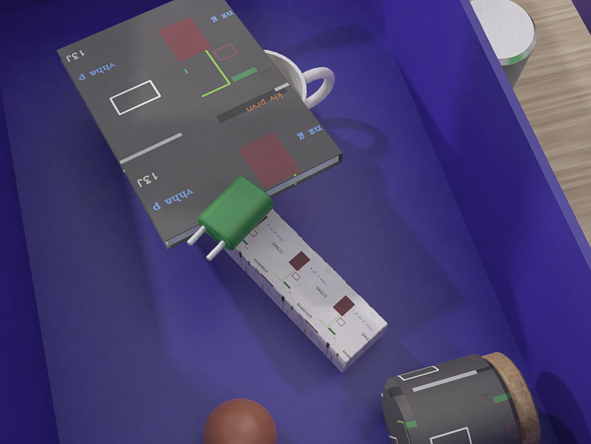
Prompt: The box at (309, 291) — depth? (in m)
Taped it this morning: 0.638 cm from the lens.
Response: That 0.638 cm doesn't fit this picture. I'd estimate 0.638 metres.

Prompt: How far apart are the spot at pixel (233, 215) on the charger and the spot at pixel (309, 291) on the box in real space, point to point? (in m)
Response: 0.116 metres

